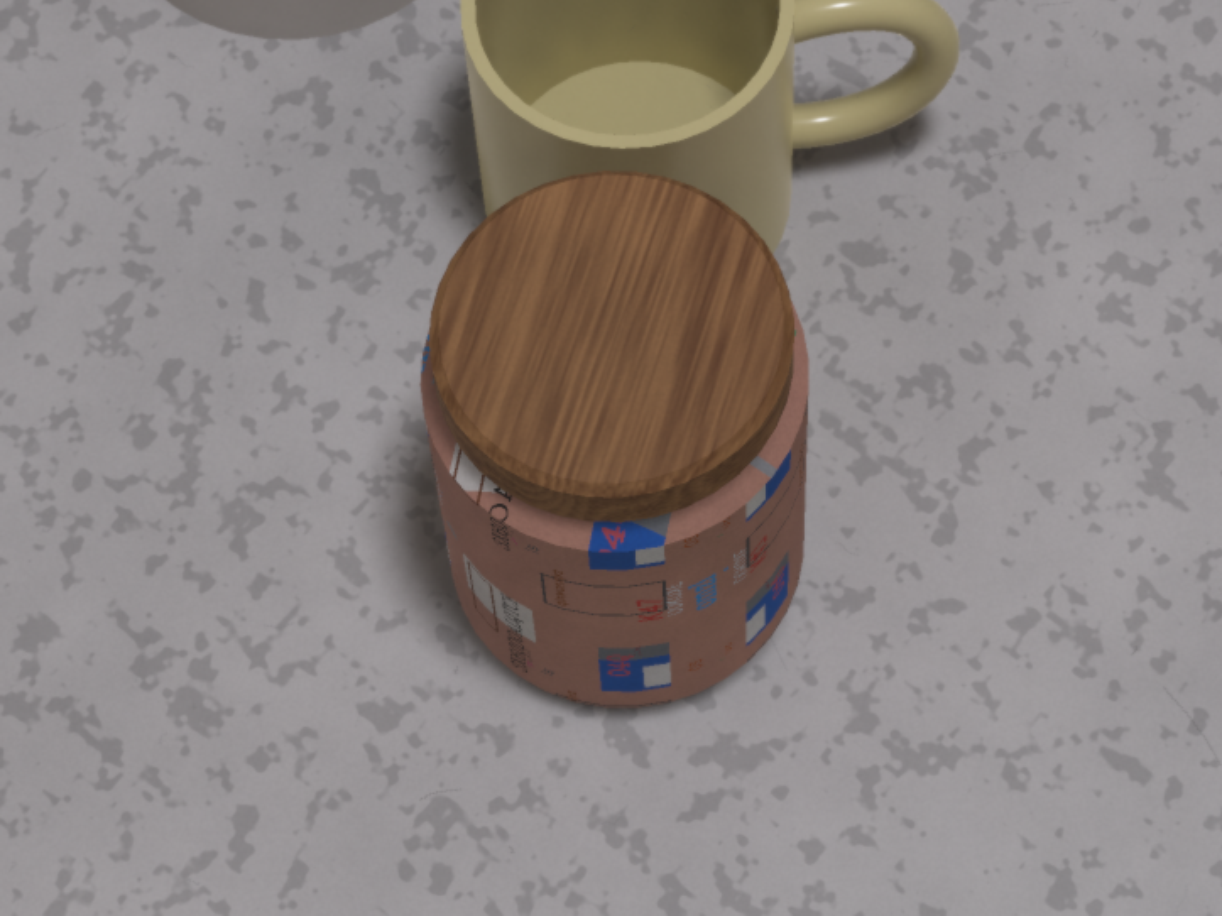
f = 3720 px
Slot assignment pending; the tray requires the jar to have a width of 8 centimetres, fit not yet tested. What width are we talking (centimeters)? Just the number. 7
